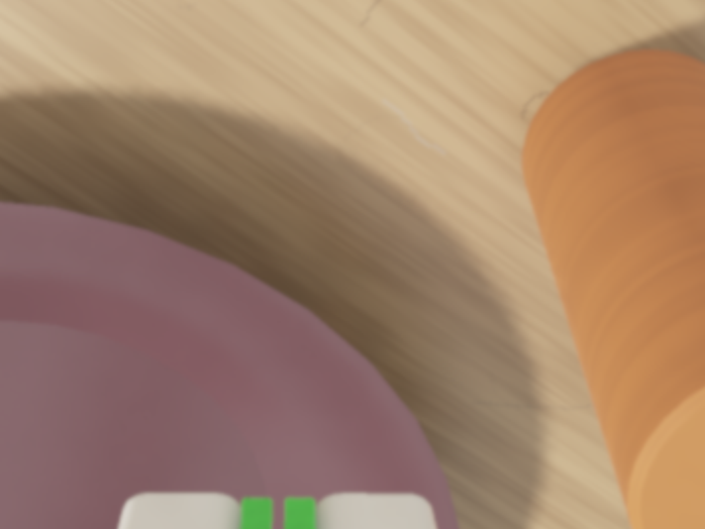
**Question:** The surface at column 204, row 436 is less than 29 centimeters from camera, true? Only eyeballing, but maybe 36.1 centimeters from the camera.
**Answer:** yes

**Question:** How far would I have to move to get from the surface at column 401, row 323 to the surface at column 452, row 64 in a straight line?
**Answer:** 5 centimeters

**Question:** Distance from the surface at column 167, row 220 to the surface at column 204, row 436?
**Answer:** 4.4 centimeters

